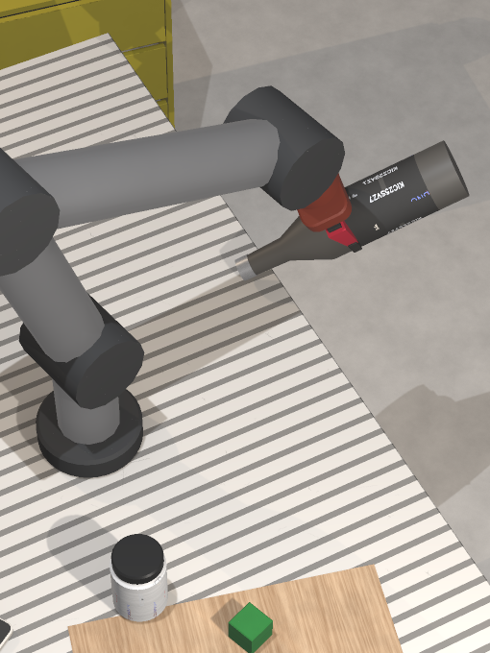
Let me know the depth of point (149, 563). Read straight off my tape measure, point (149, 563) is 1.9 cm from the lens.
That 1.9 cm doesn't fit this picture. I'd estimate 1.86 m.

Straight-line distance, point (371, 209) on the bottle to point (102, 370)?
Somewhere around 0.44 m.

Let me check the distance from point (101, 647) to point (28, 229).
0.52 m

